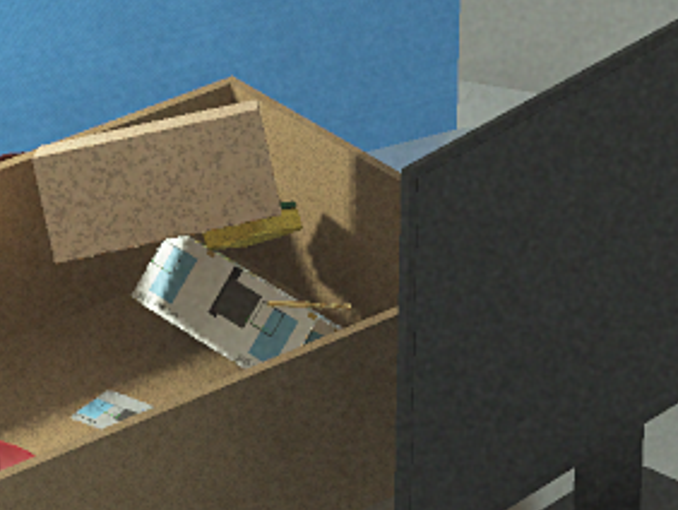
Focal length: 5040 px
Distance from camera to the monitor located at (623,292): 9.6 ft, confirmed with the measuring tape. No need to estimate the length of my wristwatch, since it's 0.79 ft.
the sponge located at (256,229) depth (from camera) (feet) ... 10.4
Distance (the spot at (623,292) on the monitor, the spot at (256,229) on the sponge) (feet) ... 1.1
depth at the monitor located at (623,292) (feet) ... 9.6
